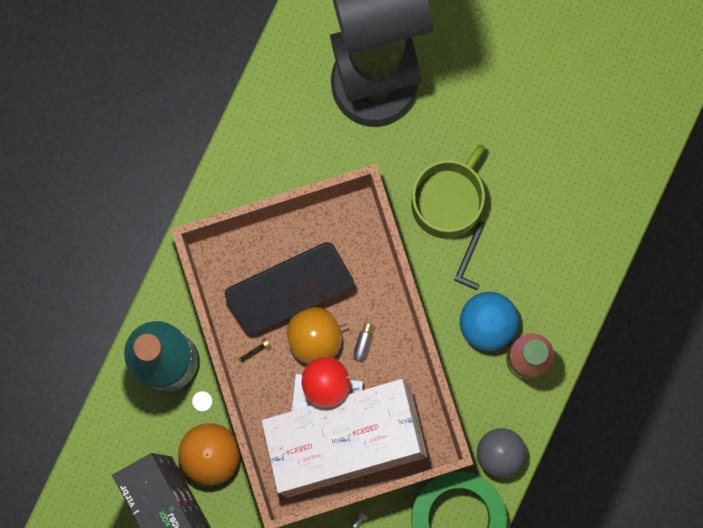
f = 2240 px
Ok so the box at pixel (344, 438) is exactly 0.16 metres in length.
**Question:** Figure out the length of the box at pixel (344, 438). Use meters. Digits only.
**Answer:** 0.16

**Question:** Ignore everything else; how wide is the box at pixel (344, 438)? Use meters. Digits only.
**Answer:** 0.08

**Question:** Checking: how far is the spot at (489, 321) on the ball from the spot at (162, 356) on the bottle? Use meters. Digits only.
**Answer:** 0.36

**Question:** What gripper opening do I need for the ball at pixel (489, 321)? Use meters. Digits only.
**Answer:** 0.06

